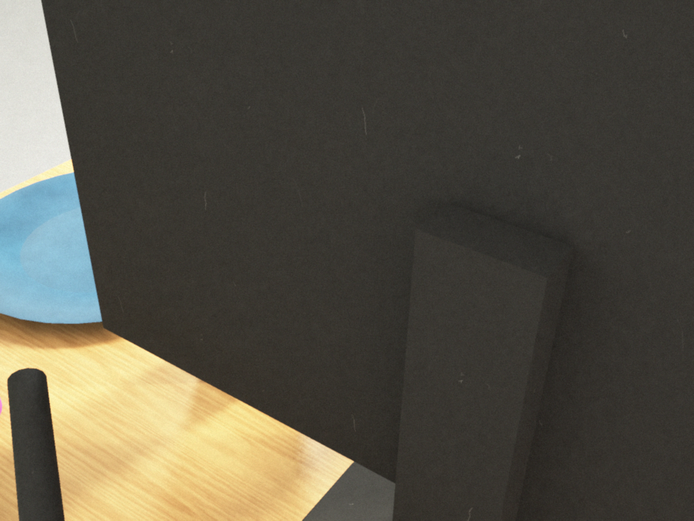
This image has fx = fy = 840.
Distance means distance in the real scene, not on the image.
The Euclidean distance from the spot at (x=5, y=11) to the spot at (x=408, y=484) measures 3.59 m.
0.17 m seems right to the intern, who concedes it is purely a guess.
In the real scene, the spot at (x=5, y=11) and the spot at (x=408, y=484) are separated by 3.59 m, point to point.
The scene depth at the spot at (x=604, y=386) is 0.34 m.
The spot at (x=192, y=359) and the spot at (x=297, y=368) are 0.09 m apart.
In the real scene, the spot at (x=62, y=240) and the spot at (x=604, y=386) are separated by 0.6 m, point to point.
